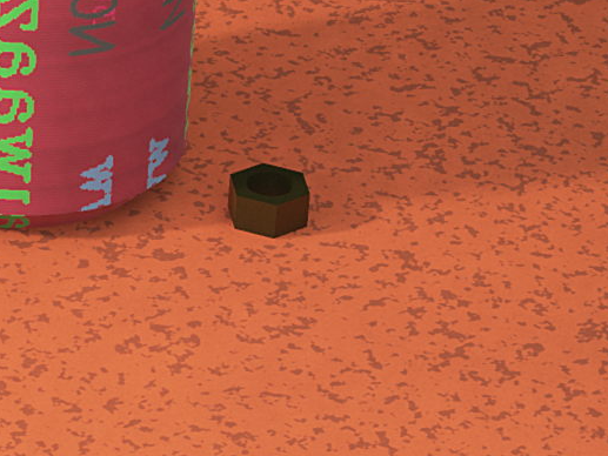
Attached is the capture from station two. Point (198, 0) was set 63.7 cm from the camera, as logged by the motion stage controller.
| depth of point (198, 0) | 63.7 cm |
